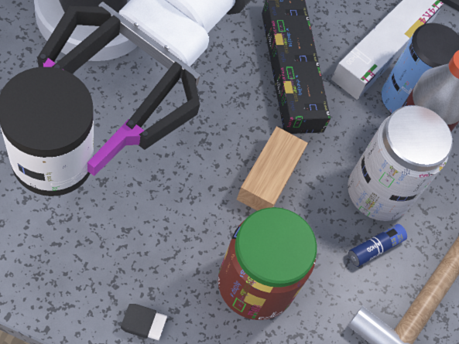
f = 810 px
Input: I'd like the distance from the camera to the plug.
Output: 817 millimeters
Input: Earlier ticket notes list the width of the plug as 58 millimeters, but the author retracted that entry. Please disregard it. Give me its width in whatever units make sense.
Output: 41 millimeters
